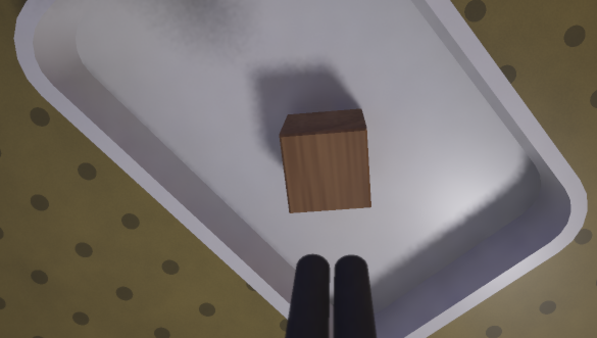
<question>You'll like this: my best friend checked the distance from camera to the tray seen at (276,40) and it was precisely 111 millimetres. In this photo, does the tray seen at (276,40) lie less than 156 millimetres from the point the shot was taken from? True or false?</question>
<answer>true</answer>
